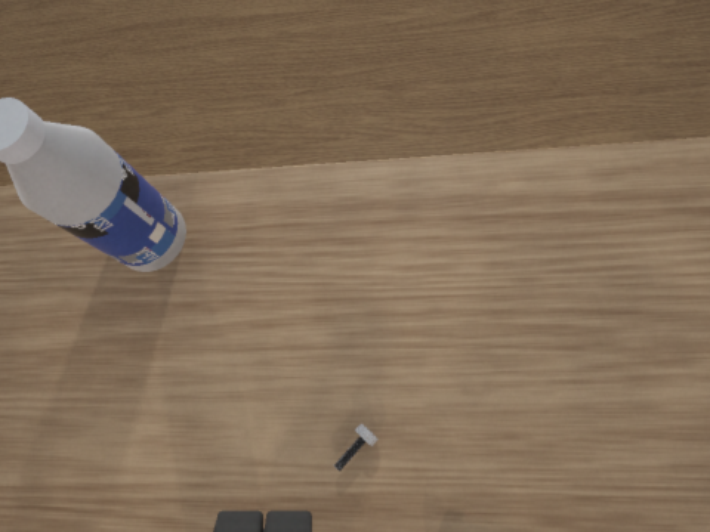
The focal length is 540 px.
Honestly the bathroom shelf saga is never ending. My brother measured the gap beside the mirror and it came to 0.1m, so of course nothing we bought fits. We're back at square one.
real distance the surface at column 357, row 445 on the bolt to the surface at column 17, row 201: 0.337m
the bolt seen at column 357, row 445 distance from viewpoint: 0.334m
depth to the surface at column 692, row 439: 0.324m
